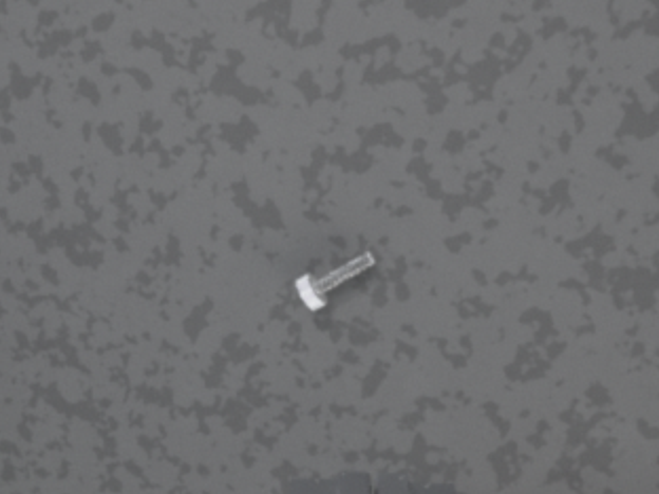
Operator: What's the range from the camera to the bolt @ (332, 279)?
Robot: 22 cm
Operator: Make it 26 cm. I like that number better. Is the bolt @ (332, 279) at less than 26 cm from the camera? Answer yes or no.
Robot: Yes
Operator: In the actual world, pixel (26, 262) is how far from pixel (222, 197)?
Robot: 8 cm
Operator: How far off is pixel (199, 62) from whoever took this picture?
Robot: 22 cm
